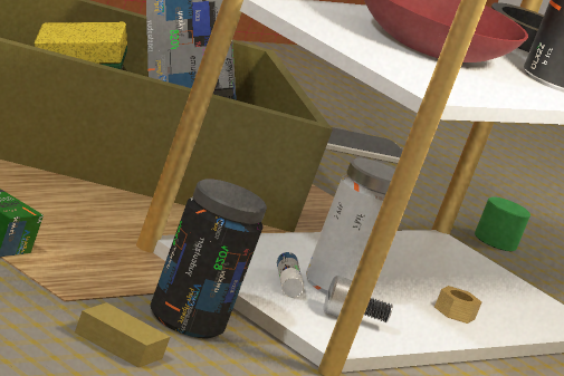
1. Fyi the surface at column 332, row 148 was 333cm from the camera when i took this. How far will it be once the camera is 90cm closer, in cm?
243
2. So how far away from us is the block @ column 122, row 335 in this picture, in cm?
235
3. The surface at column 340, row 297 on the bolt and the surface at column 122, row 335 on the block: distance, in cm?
34
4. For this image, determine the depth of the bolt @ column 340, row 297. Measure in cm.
261
